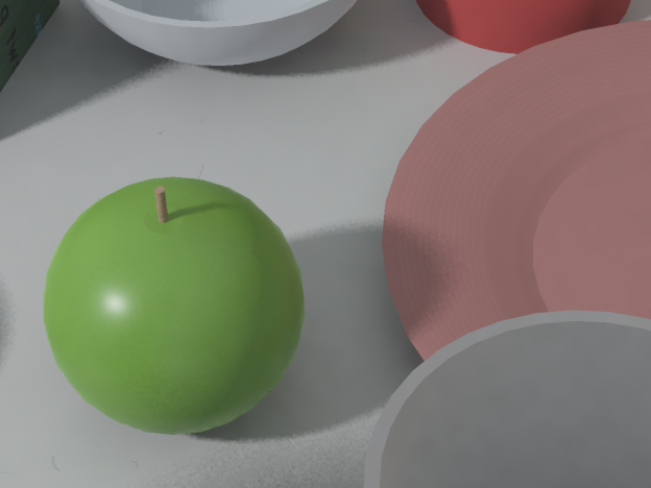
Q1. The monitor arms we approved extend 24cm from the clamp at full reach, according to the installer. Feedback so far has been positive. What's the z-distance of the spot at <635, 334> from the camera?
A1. 33.4cm

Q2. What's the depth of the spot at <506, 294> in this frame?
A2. 45.7cm

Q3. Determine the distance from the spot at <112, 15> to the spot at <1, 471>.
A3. 15.5cm

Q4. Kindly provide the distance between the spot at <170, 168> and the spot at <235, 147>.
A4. 2.2cm

